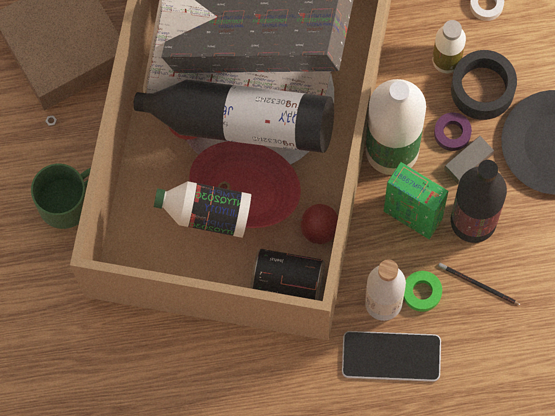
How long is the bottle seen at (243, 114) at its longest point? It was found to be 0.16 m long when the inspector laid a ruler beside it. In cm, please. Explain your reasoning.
Actual span ≈ 16.0 cm (from the question)
No estimate is needed, so the answer is 16.0 cm.
